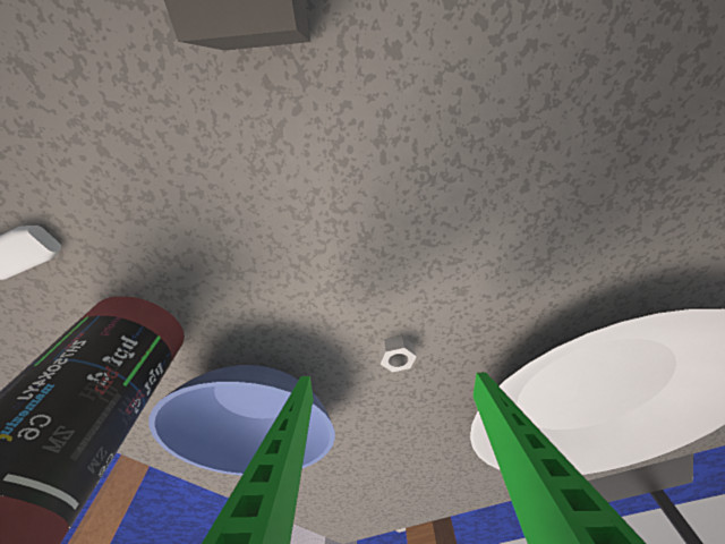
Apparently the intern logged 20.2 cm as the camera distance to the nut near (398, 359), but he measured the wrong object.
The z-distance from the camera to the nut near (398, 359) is 18.4 cm.
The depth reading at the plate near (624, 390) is 21.4 cm.
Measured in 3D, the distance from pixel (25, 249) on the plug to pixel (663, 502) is 226.4 cm.
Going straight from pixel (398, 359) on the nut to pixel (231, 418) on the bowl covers 12.9 cm.
